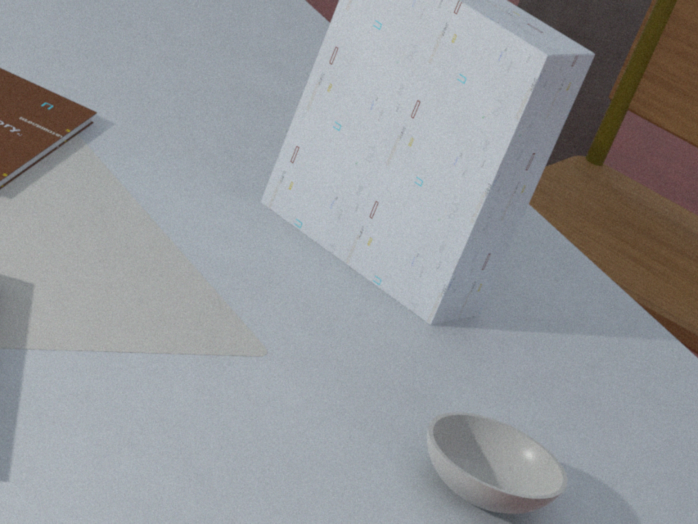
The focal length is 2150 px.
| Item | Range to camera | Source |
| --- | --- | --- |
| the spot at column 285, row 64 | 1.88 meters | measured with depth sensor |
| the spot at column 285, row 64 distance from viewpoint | 1.88 meters. |
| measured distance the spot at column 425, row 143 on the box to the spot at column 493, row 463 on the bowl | 0.26 meters. |
